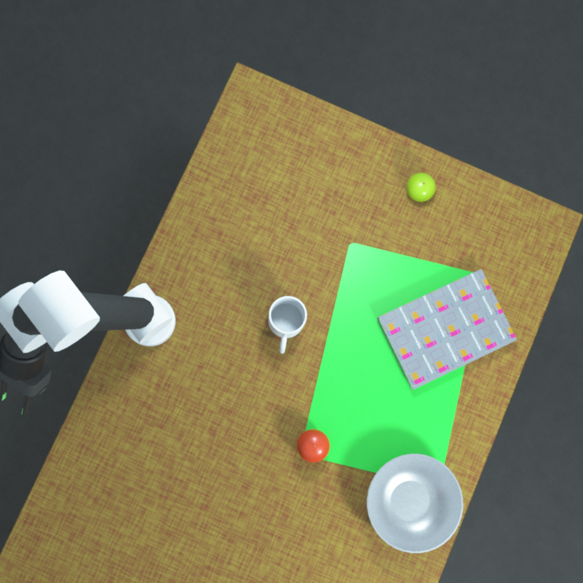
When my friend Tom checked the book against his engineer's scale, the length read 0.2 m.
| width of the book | 0.13 m. |
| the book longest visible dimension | 0.2 m. |
